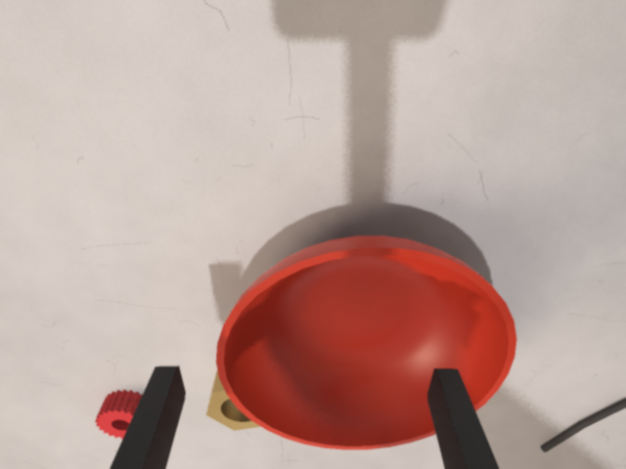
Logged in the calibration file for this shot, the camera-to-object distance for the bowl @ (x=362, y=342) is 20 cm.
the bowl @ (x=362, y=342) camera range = 20 cm.
